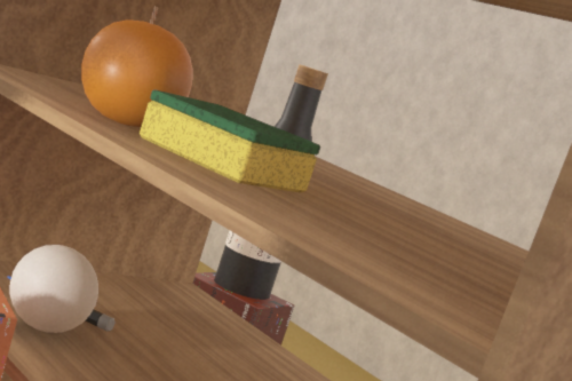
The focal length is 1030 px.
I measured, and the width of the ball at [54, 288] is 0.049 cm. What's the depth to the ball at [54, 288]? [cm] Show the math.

0.049 cm can't be right, so I'll go by the picture.
Real span ≈ 5.4 cm
Edges: (10, 288), (97, 288)
Apparent span = 97 − 10 = 87 px
Depth = focal length × real span / apparent span = 1030 × 5.4 / 87 = 63.9 cm
